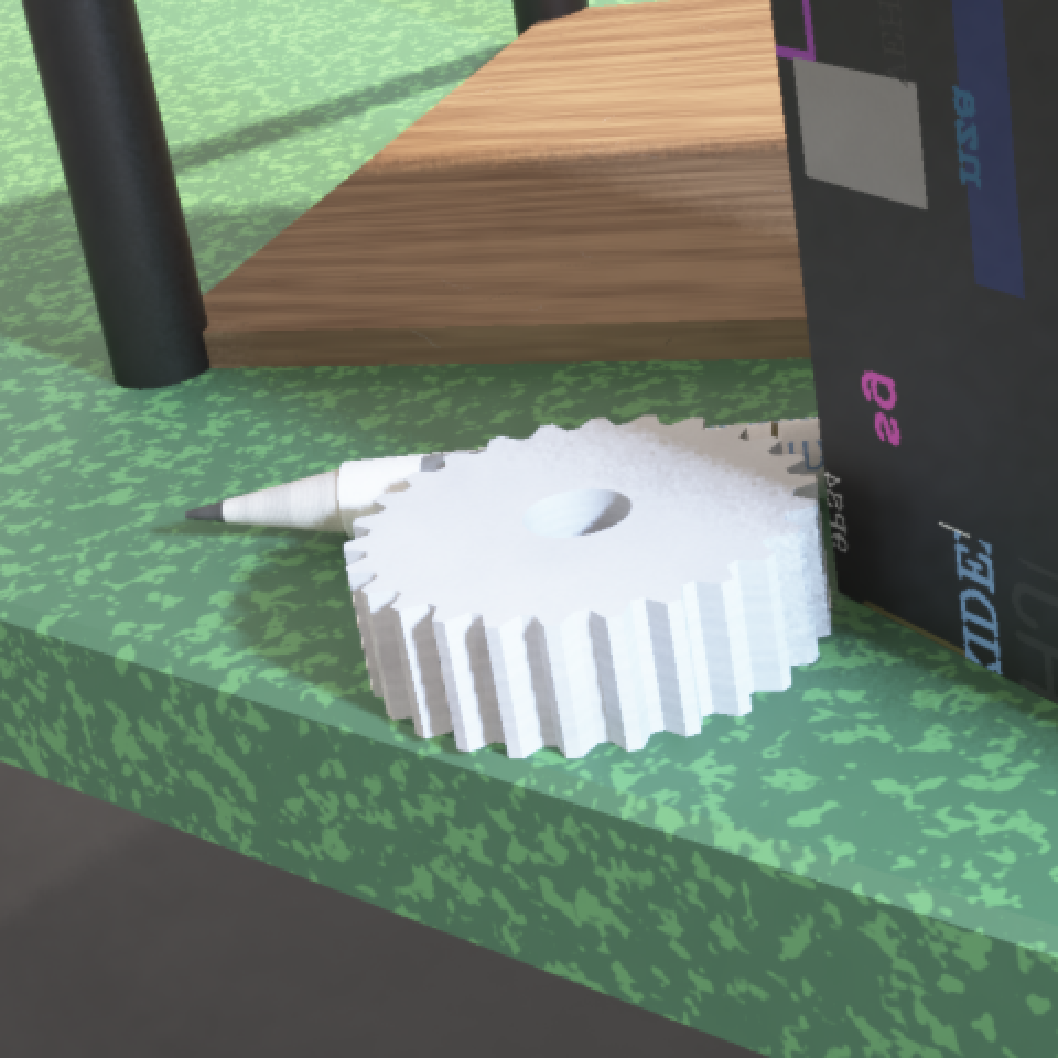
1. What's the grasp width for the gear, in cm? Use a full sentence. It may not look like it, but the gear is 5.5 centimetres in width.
The gear measures 5.5 centimetres across.
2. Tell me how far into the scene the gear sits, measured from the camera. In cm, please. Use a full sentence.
Measured from the camera, the gear is 26.4 centimetres away.
